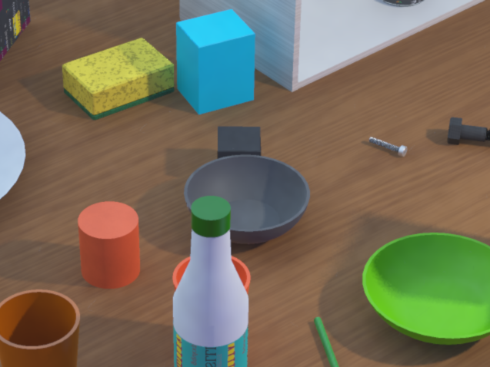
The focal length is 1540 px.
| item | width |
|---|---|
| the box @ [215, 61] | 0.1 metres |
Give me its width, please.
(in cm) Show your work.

Real size ≈ 10.0 cm (as stated)
No estimate is needed, so the answer is 10.0 cm.
